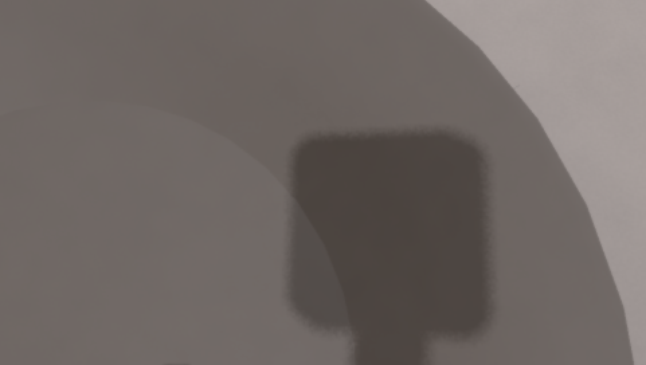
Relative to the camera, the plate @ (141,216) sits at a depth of 157 millimetres.
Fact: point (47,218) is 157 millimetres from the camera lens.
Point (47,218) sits 157 millimetres from the camera.
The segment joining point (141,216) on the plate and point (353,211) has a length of 48 millimetres.
